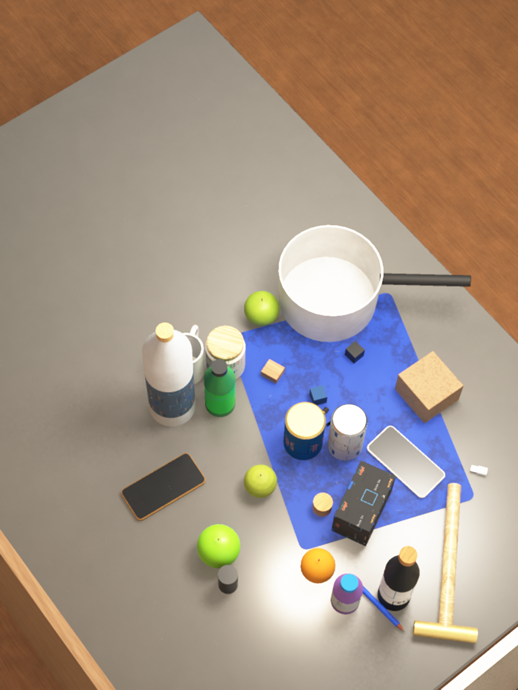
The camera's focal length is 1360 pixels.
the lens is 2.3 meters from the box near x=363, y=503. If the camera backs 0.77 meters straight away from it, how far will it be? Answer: 3.07 meters
